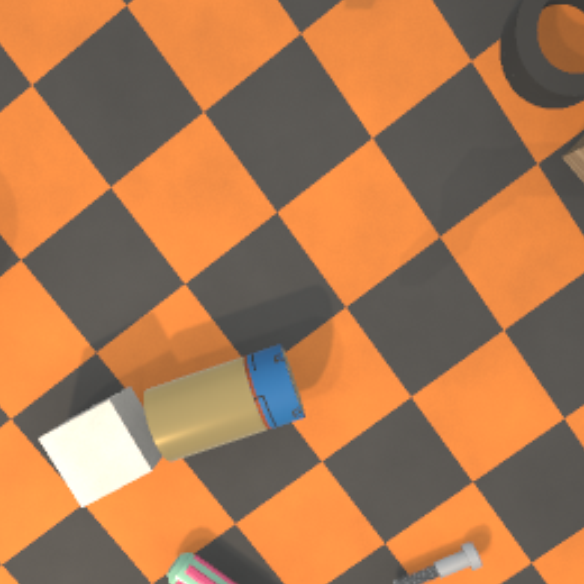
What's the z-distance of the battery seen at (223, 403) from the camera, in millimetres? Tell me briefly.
247 millimetres.
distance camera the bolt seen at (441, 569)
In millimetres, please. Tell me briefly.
Depth: 270 millimetres.
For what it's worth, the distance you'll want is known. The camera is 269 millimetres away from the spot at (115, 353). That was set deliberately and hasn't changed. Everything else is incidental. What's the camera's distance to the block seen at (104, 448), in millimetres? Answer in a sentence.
The camera is 237 millimetres from the block seen at (104, 448).
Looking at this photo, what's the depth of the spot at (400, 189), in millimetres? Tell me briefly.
Depth: 268 millimetres.
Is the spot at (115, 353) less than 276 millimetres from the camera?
yes
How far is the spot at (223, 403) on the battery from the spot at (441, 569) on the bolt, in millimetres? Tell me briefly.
125 millimetres
